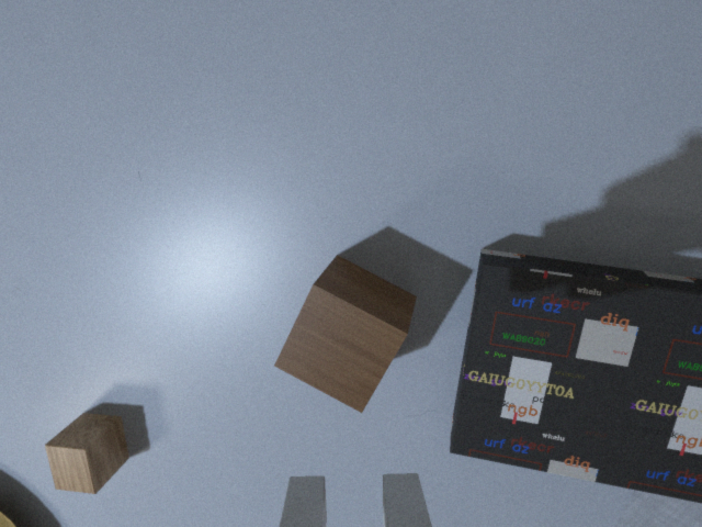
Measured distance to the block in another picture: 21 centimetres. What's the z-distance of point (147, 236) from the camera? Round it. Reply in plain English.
The distance from the camera to point (147, 236) is 26 centimetres.
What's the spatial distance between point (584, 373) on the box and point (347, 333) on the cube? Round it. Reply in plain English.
The Euclidean distance from point (584, 373) on the box to point (347, 333) on the cube measures 10 centimetres.
